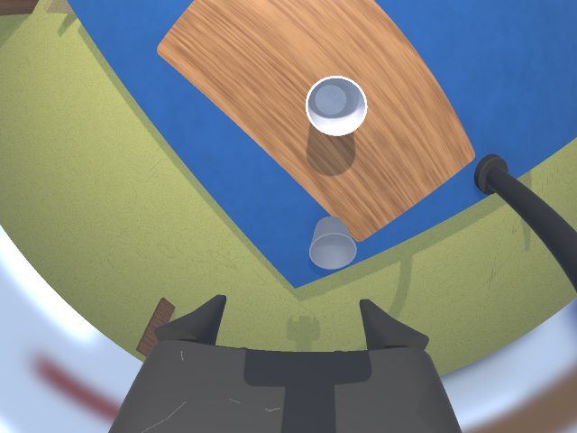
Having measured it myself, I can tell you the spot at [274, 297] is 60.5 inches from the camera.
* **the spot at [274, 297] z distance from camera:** 60.5 inches
